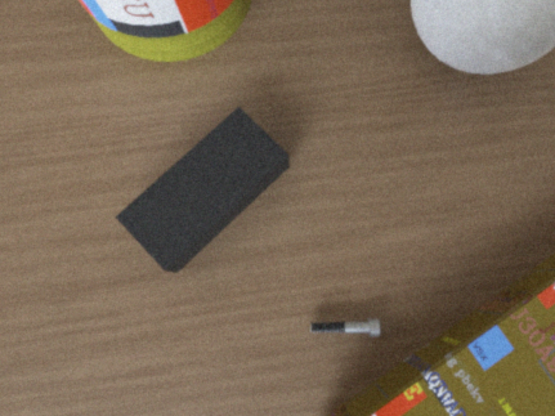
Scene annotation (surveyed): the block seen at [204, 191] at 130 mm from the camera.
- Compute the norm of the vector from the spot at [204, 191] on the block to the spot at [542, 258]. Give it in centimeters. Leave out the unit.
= 11.7
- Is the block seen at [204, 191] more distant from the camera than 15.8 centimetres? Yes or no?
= no
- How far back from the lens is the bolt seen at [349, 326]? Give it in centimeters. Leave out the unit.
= 12.8
